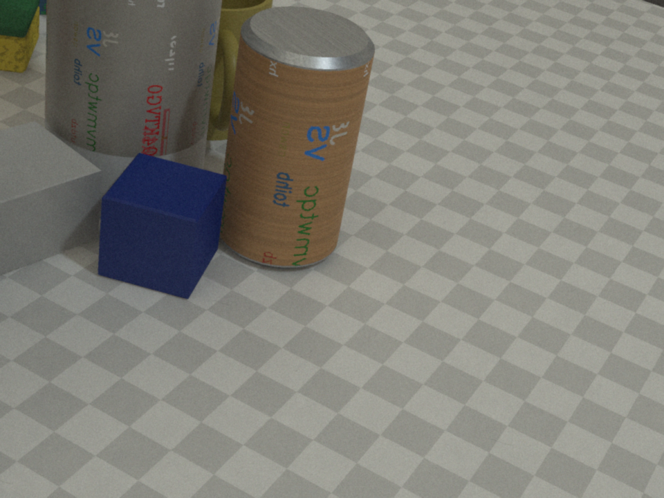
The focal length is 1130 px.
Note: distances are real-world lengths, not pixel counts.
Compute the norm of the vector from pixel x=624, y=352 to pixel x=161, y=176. 252 mm
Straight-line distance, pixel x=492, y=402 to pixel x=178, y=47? 230 mm
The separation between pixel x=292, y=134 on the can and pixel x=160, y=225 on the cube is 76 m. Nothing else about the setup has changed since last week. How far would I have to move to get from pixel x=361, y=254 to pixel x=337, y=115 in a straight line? 100 mm
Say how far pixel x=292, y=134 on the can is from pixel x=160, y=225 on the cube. I think there's been a mix-up: it looks like 76 mm, not 76 m.
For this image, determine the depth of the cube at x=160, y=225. 536 mm
